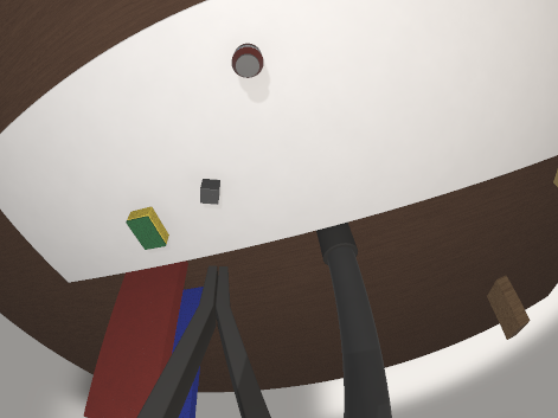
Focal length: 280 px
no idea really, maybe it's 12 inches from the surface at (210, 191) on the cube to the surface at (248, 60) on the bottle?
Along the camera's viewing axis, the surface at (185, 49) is 14.4 inches out.
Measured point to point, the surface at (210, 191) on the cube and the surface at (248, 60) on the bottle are 10.2 inches apart.
